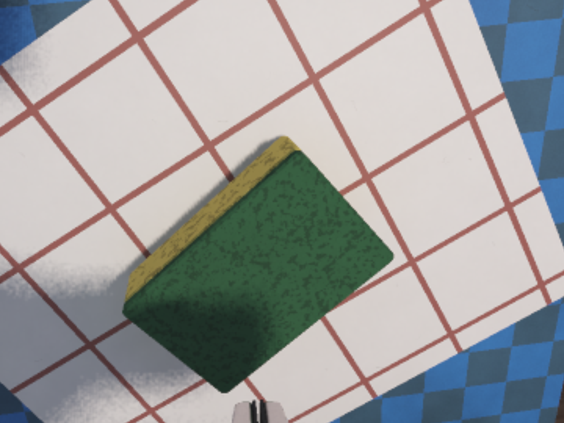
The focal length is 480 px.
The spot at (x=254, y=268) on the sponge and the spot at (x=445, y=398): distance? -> 16.7cm.
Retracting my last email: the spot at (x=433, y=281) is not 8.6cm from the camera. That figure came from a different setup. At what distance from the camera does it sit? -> 26.3cm.
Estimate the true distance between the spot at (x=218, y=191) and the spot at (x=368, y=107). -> 7.8cm.
